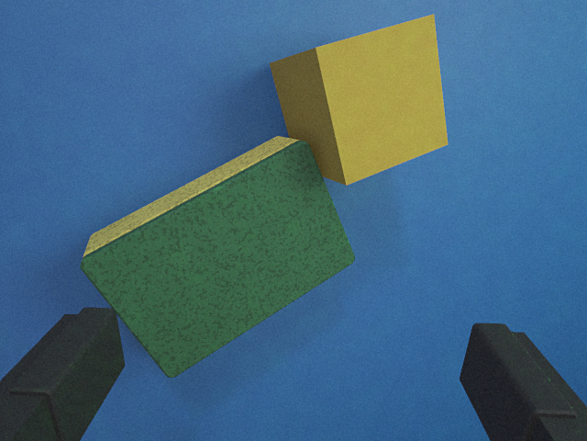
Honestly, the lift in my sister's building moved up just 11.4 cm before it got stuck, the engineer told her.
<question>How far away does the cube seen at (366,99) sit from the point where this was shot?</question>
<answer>About 13.8 cm.</answer>
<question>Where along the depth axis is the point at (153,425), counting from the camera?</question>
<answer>About 19.7 cm.</answer>
